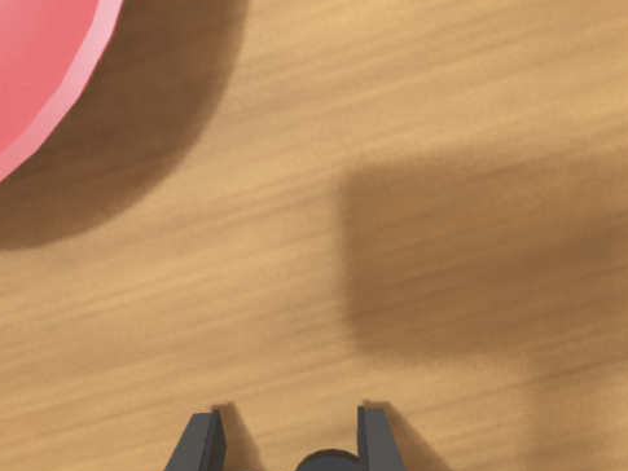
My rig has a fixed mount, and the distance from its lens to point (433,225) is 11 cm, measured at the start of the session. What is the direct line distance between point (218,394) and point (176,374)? 1.1 cm
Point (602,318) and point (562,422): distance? 2.6 cm
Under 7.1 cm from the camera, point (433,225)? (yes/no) no
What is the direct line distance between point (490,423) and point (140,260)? 8.9 cm
